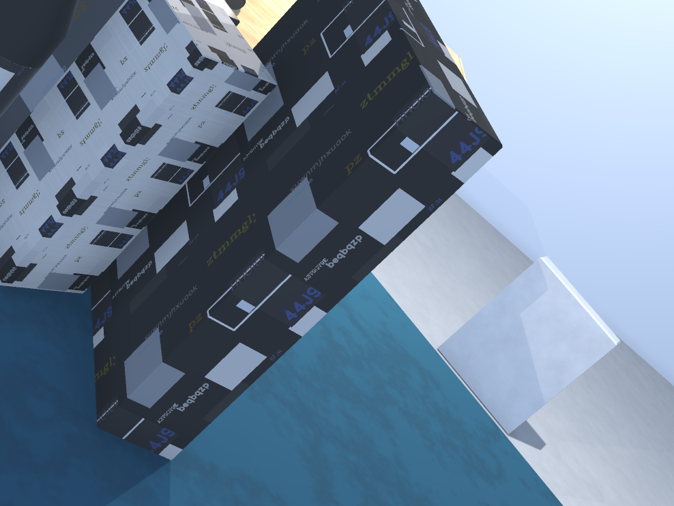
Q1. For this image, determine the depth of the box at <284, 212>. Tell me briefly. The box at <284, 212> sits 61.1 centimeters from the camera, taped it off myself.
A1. Depth: 61.1 centimeters.

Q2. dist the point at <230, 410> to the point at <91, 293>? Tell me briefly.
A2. 12.3 centimeters

